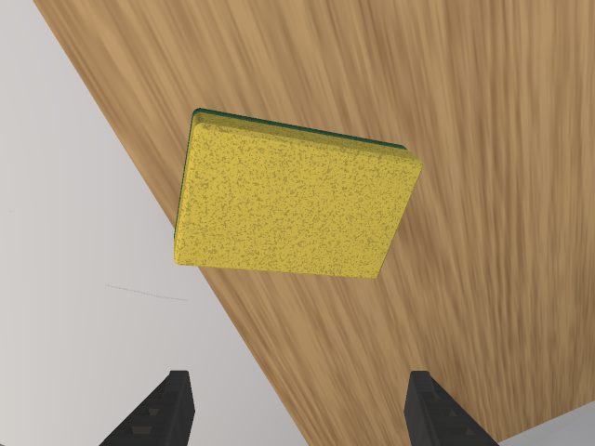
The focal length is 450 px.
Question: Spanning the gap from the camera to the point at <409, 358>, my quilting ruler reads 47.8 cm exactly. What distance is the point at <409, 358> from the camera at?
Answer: 47.8 cm

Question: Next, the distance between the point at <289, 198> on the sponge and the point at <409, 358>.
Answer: about 26.4 cm

